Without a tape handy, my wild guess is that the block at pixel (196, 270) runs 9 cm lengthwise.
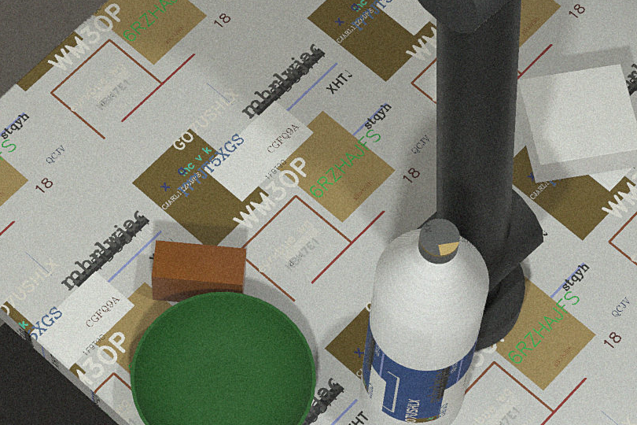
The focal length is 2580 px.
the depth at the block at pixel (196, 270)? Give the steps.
Actual size ~ 7.8 cm
Endpoints: (153, 269), (244, 278)
Apparent size = sqrt((244 - 153)**2 + (278 - 269)**2) = 91 px
Depth = focal length * actual size / apparent size = 2580 * 7.8 / 91 = 221.1 cm
